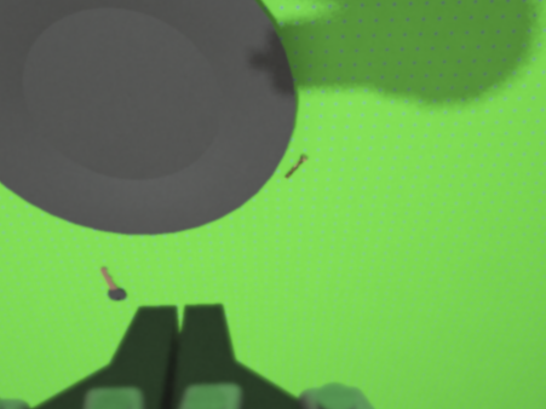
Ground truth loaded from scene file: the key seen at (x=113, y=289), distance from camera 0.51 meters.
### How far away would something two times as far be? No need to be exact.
1.02 meters

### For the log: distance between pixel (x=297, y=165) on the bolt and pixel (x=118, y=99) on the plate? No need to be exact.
0.15 meters

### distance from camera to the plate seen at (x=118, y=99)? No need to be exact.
0.36 meters

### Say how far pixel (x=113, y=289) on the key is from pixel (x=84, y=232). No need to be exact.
0.08 meters

